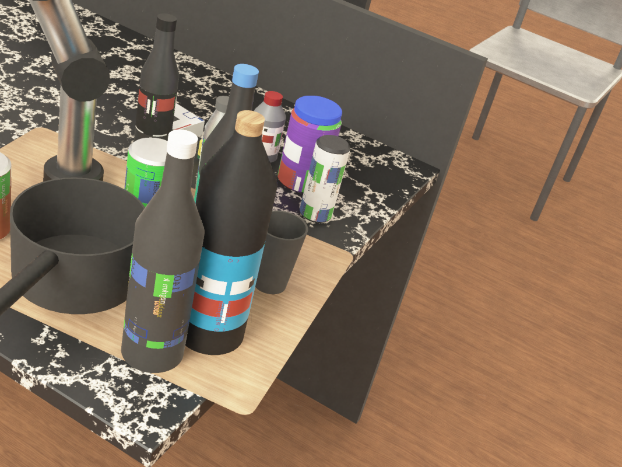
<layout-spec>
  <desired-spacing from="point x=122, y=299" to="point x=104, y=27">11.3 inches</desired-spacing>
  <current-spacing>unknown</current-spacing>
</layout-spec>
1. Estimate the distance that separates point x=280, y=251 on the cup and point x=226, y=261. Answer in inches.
~6.4 inches
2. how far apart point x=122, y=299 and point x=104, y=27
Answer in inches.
~34.4 inches
